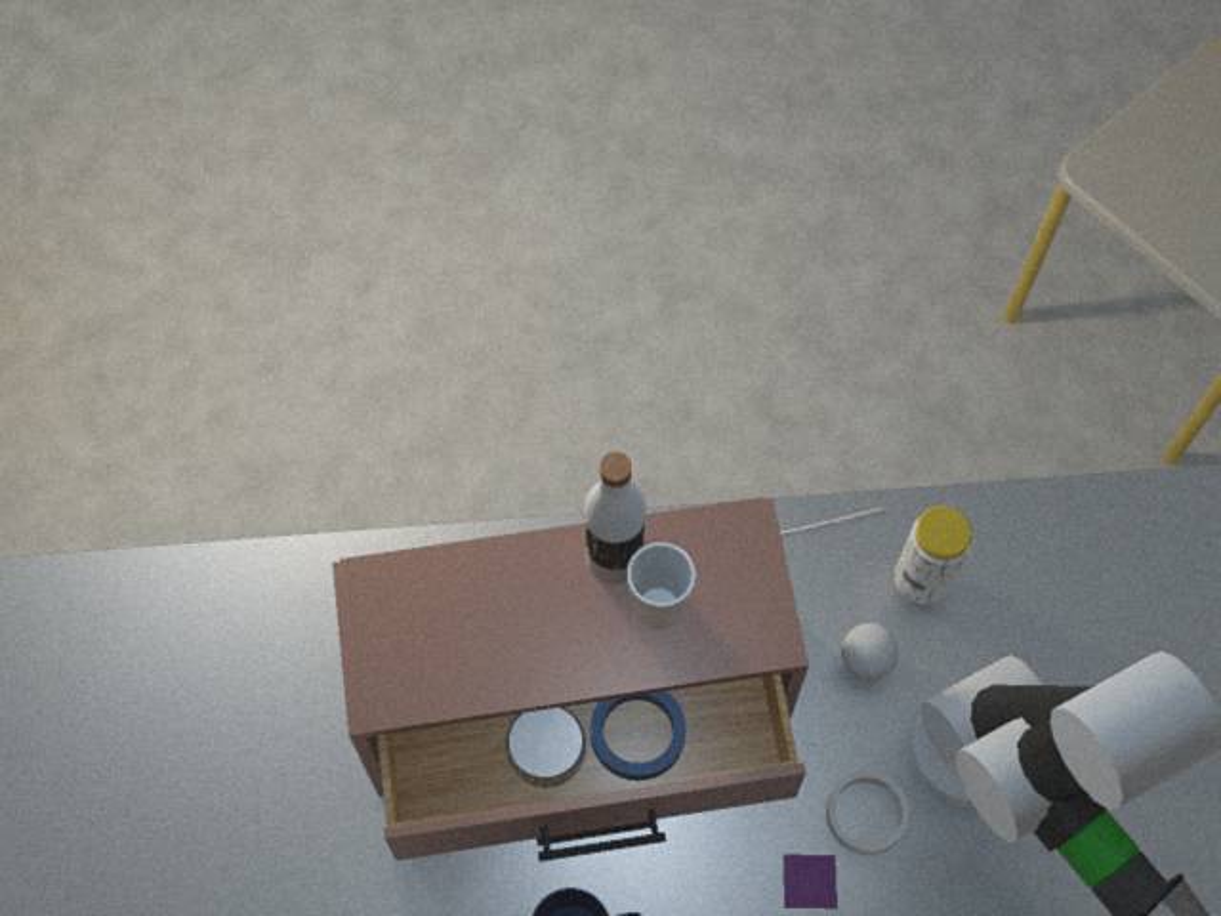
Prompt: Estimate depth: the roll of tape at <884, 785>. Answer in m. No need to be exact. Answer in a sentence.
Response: It's roughly 1.9 metres from the lens.

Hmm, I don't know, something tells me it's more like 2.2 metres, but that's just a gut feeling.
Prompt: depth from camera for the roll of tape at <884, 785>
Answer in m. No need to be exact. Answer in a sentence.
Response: It's 1.9 metres away.

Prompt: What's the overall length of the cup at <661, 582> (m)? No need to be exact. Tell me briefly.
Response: close to 0.1 metres

